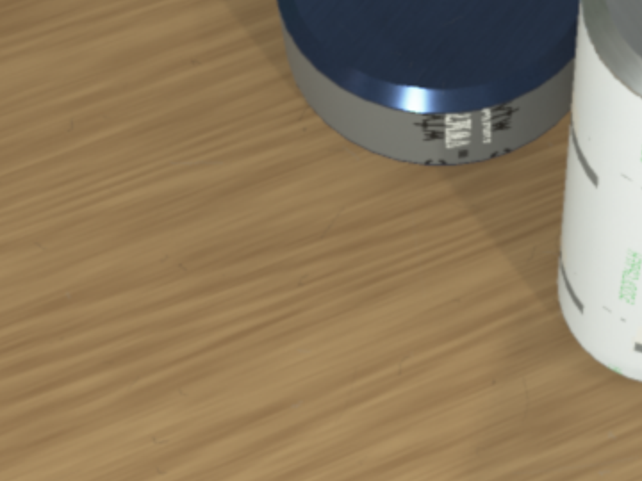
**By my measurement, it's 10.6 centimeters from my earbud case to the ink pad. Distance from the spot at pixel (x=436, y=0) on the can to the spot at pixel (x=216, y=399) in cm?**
Roughly 11.2cm.

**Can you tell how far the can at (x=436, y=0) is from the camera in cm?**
Roughly 43.4cm.

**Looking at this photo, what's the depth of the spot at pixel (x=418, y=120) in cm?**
Roughly 42.9cm.

